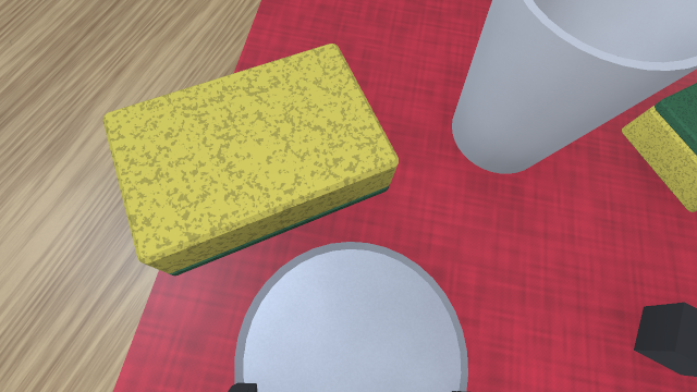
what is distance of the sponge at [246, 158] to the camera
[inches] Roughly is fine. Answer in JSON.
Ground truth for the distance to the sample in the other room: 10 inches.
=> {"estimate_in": 6}
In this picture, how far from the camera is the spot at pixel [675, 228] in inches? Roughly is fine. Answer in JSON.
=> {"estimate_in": 8}
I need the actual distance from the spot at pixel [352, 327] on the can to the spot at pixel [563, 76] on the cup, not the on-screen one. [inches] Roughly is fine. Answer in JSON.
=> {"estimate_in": 4}
